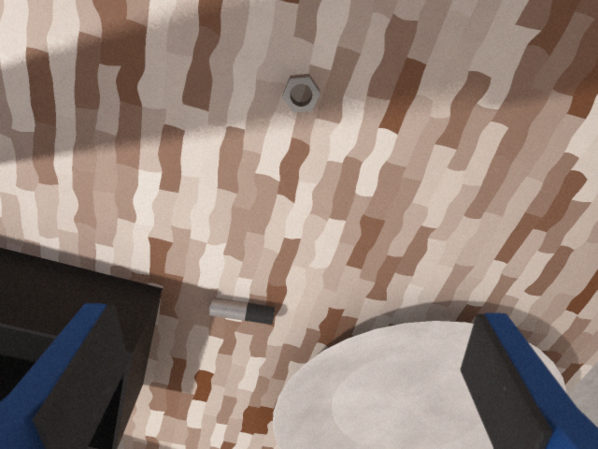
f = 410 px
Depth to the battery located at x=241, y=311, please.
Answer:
Roughly 31.8 cm.
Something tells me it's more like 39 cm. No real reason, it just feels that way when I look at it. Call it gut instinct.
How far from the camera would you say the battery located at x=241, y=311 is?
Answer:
Roughly 31.8 cm.
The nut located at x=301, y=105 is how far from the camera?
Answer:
Roughly 24.2 cm.
